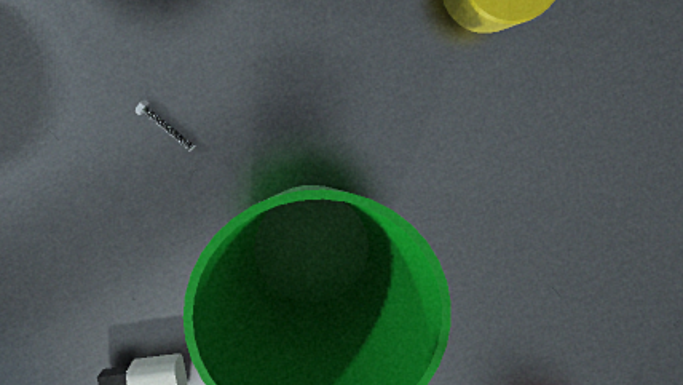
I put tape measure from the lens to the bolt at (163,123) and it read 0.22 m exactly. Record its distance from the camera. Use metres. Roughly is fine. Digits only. 0.22
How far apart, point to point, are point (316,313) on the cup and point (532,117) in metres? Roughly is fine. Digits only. 0.13
